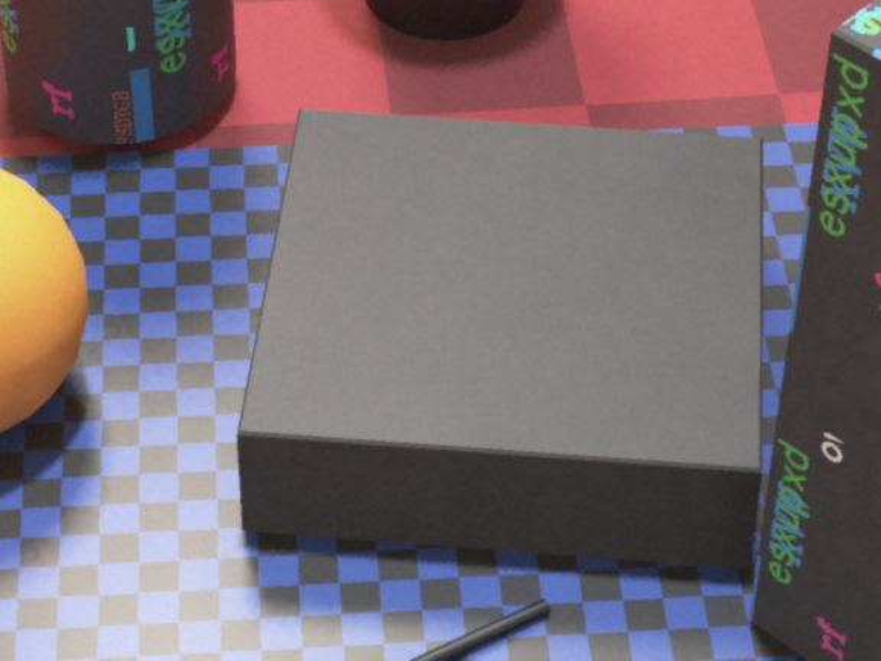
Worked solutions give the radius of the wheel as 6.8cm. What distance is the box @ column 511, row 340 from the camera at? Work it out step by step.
Physical size ≈ 12.4 cm
Endpoints: (259, 316), (761, 354)
Size in pixels = √((761 − 259)² + (354 − 316)²) = 503 px
Focal length ≈ 2740 px
Distance from the camera = focal length × physical size ÷ size in pixels = 2740 × 12.4 ÷ 503 = 67.5 cm
